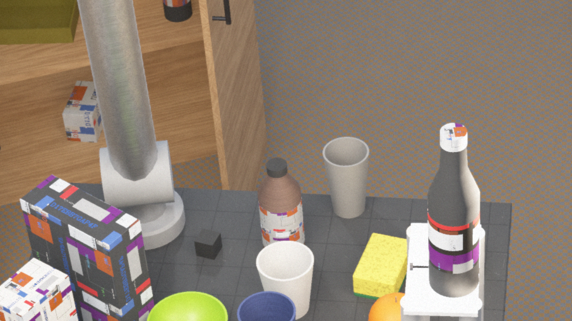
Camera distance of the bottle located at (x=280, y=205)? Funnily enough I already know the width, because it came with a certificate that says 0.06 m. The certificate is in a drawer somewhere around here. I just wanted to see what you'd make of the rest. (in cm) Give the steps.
Real size = 6.0 cm (given)
Opposite edges: (259, 204), (301, 200)
Size in pixels = √((301 - 259)² + (204 - 200)²) = 42 px
Focal length ≈ 1720 px
Distance from the camera = focal length · real size / size in pixels = 1720 · 6.0 / 42 = 245.7 cm
